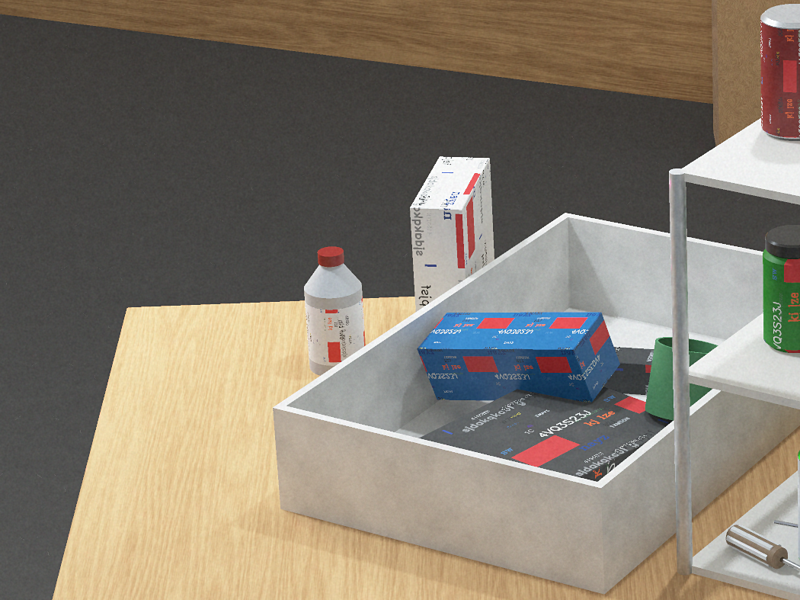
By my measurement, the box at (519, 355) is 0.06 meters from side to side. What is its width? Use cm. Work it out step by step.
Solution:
Actual size = 6.0 cm (as stated)
Answer: 6.0 cm
